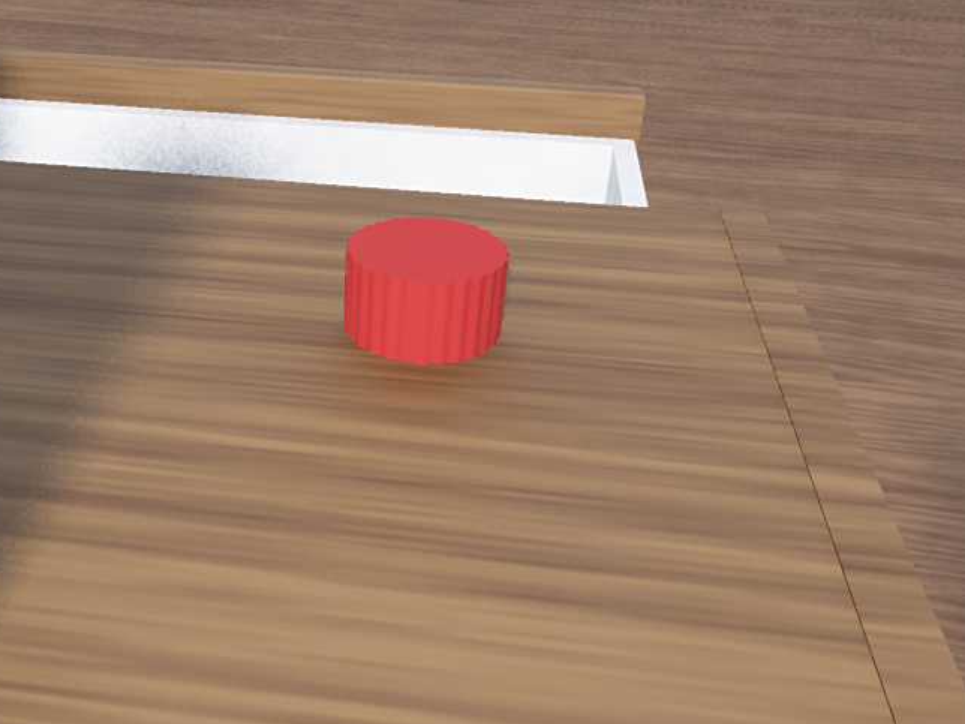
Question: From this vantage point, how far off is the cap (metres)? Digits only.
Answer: 0.234

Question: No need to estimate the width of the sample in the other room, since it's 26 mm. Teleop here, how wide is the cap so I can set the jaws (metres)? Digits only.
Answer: 0.032

